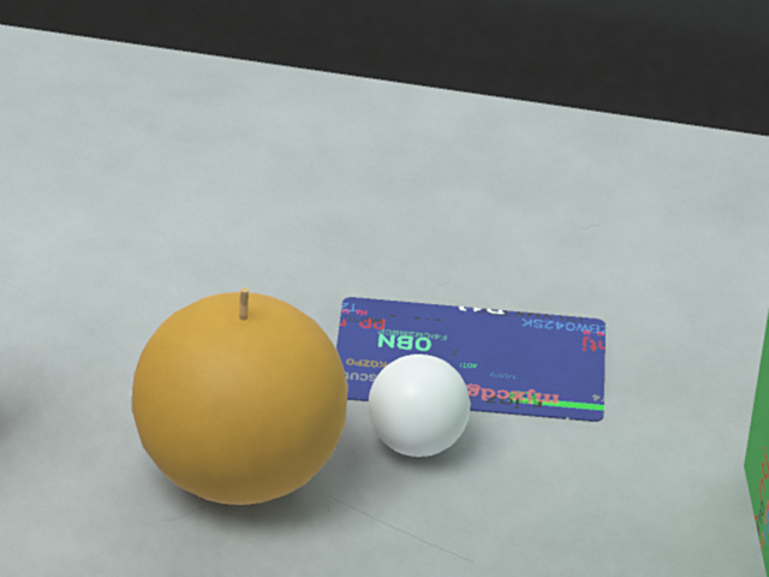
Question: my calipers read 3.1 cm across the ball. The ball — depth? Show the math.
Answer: Real size ≈ 3.1 cm (given)
Edges: (368, 405), (469, 405)
Size in the image = 469 − 368 = 101 px
Focal length ≈ 3320 px
Depth = focal length × real size ÷ size in the image = 3320 × 3.1 ÷ 101 = 101.9 cm
